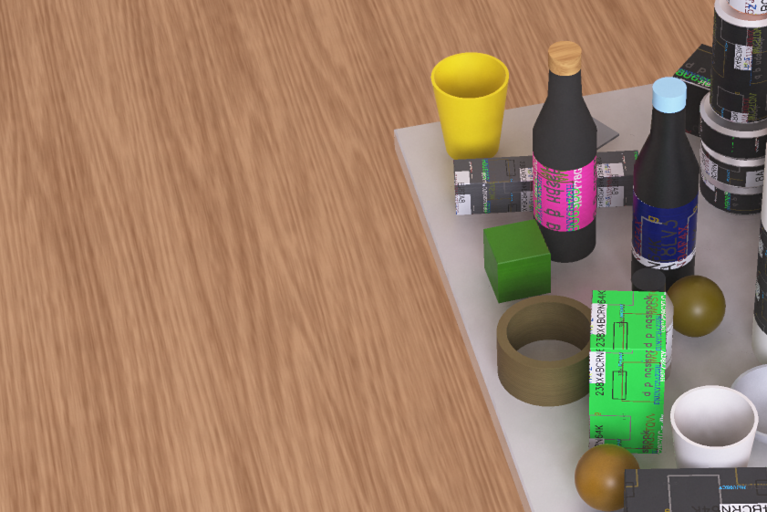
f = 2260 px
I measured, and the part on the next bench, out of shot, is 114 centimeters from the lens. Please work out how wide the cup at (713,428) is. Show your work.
Depth ~ 189.9 cm
Edges: (671, 426), (756, 426)
Apparent span = 756 - 671 = 85 px
True span = depth * apparent span / focal length = 189.9 * 85 / 2260 = 7.1 cm
